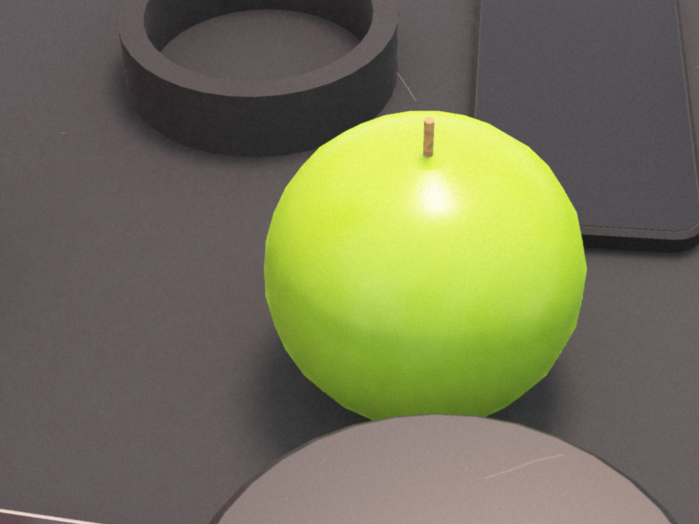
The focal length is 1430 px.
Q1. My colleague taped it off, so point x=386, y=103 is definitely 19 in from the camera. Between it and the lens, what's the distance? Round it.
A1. 19 in

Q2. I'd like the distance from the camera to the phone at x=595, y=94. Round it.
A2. roughly 19 in

